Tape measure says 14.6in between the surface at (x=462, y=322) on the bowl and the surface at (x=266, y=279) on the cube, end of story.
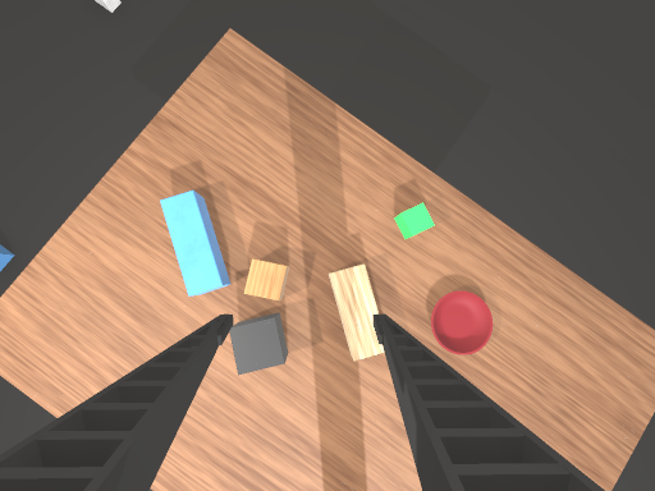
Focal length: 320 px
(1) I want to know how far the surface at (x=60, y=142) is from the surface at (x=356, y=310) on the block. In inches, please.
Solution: 78.1
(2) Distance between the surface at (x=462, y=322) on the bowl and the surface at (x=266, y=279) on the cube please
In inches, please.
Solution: 14.6
